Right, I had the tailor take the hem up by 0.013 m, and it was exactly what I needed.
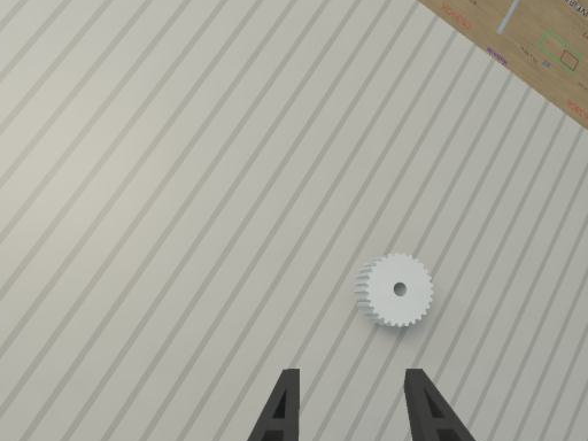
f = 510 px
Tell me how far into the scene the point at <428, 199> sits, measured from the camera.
0.321 m.
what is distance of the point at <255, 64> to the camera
0.311 m.
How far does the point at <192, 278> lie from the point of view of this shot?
0.283 m.
